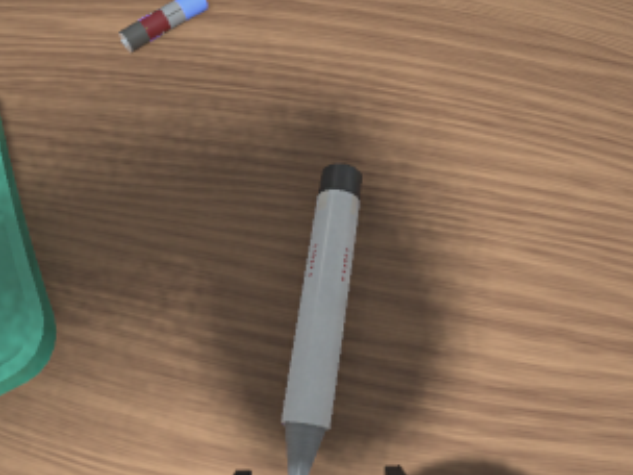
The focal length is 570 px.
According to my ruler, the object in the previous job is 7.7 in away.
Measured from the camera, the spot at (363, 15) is 11.8 in away.
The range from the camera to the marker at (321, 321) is 8.1 in.
